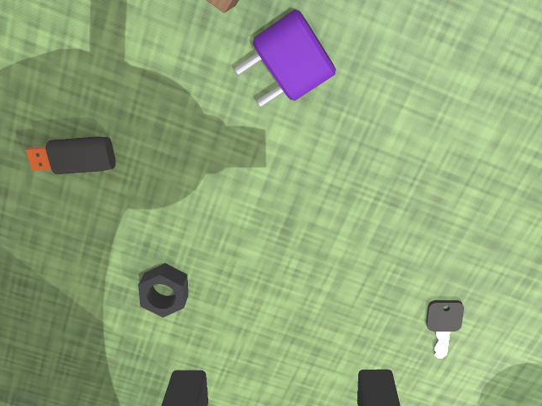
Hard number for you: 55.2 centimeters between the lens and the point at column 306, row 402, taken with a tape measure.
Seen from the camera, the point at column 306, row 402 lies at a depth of 55.2 centimeters.
